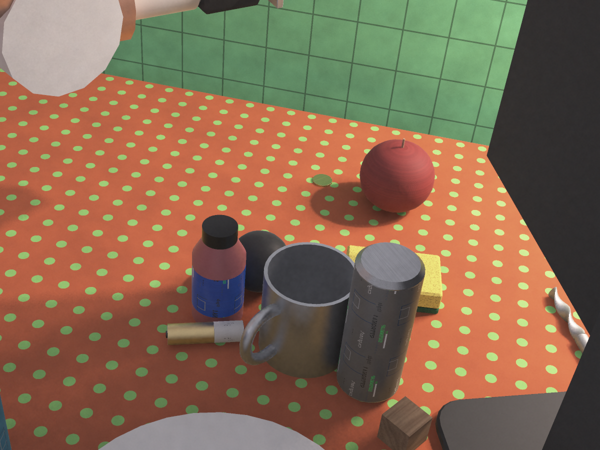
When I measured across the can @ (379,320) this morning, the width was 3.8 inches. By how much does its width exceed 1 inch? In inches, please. 2.8 inches
